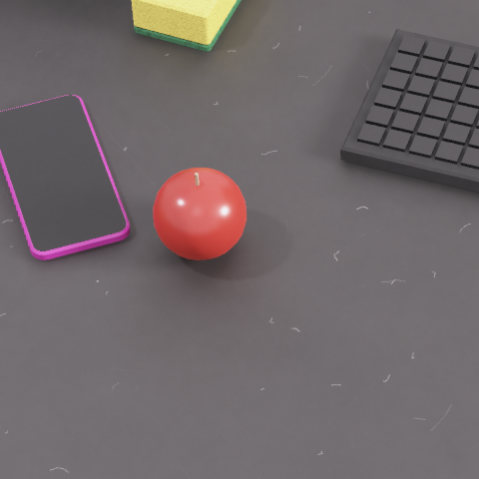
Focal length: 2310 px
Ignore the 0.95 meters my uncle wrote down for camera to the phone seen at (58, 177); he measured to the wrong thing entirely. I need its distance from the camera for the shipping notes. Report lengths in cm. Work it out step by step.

Actual size ≈ 7.0 cm
Edge pixels: (11, 192), (105, 160)
Size in pixels = √((105 - 11)² + (192 - 160)²) = 99 px
Depth = focal length · actual size / size in pixels = 2310 · 7.0 / 99 = 163.3 cm
